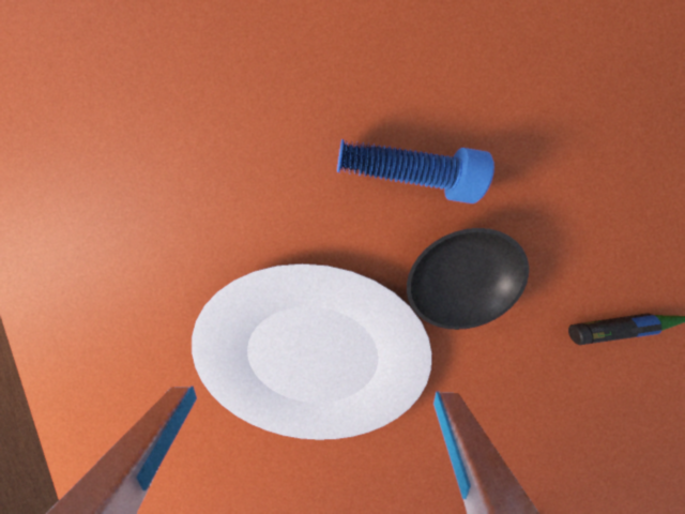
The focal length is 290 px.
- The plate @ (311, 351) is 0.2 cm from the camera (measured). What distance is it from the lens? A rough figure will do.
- I think there's been a mix-up: it looks like 26 cm, not 0.2 cm.
